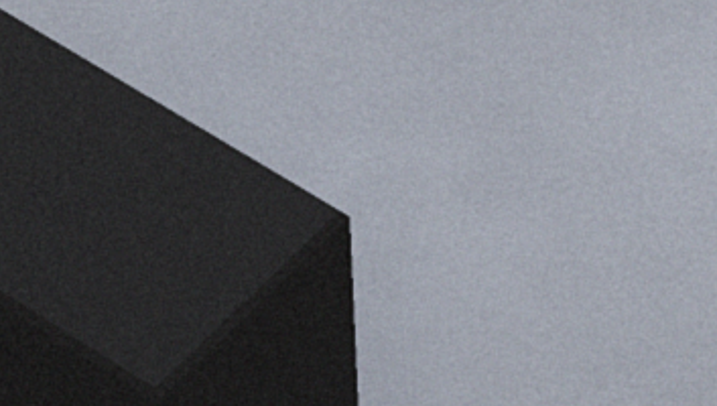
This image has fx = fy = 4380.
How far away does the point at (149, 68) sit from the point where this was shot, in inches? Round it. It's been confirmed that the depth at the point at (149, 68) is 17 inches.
17 inches
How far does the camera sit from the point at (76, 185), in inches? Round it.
15 inches
